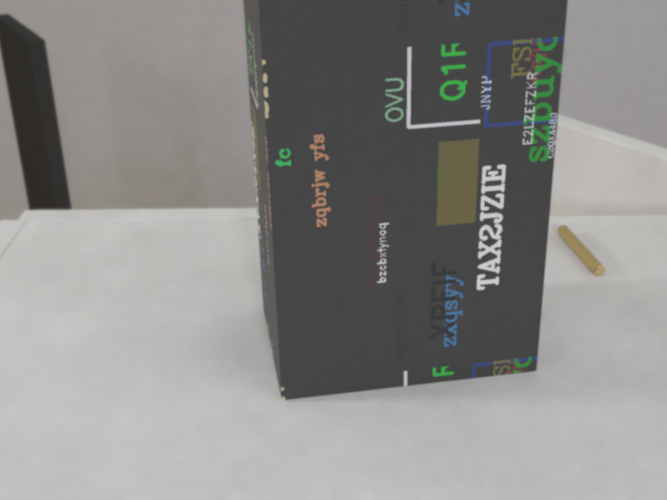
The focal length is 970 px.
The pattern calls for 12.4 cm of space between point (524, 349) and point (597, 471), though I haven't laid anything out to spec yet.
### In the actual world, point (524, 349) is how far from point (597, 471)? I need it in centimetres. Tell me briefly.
About 6 centimeters apart.

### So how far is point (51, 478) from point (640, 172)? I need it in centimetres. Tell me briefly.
39.7 centimeters or so.

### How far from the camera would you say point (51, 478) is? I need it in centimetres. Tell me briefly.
Somewhere near 32.2 centimeters.

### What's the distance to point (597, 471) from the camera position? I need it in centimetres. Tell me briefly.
Somewhere near 31.9 centimeters.

